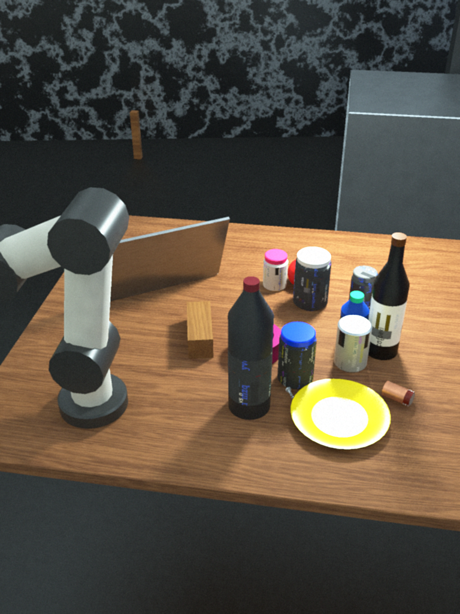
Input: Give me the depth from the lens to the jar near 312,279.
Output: Depth: 1.62 m.
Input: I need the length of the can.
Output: About 0.13 m, I think.
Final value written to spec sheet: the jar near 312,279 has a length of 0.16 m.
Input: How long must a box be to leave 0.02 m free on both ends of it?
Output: Going by the figure you gave, it's 0.2 m.
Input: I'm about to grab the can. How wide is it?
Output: 0.07 m wide.
